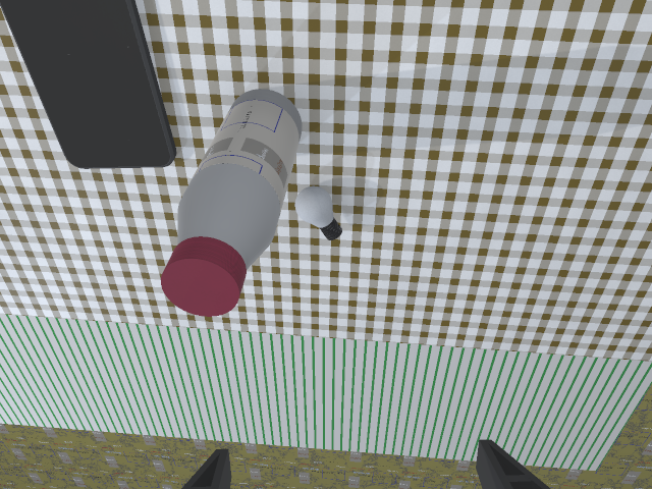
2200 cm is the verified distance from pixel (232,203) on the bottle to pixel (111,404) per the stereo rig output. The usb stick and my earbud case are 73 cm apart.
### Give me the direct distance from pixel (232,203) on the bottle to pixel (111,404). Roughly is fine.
Roughly 38 cm. The 2200 cm figure must have the wrong number or unit.

